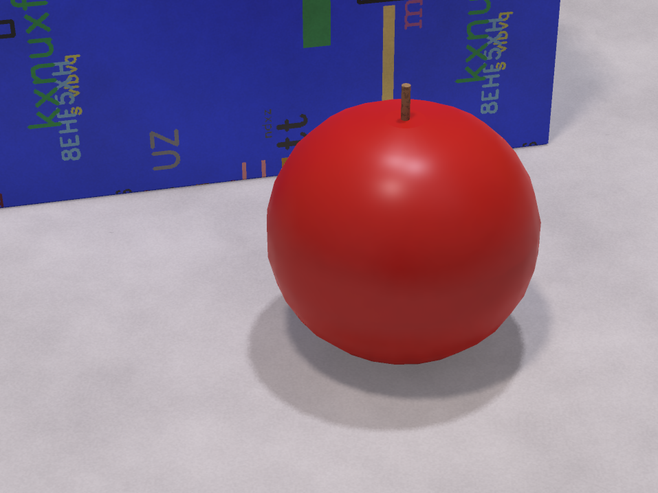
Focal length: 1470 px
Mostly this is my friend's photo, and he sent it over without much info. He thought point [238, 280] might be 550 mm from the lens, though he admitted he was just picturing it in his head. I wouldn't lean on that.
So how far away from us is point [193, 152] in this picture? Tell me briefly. The depth of point [193, 152] is 508 mm.
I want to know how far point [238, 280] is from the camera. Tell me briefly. The depth of point [238, 280] is 465 mm.
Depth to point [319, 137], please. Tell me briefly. Along the camera's viewing axis, point [319, 137] is 406 mm out.
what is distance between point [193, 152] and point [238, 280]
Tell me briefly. The segment joining point [193, 152] and point [238, 280] has a length of 63 mm.
